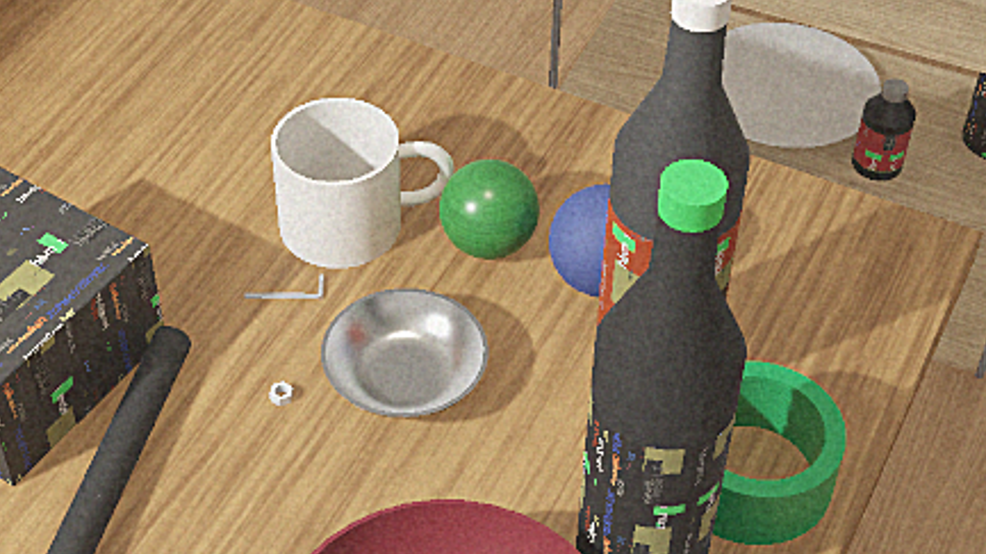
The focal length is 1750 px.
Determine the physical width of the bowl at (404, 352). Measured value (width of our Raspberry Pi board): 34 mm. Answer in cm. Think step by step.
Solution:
Distance from the camera ≈ 109.5 cm
Opposite edges: (322, 353), (486, 353)
Span in pixels = 486 - 322 = 164 px
True span = distance from the camera · span in pixels / focal length = 109.5 · 164 / 1750 = 10.3 cm
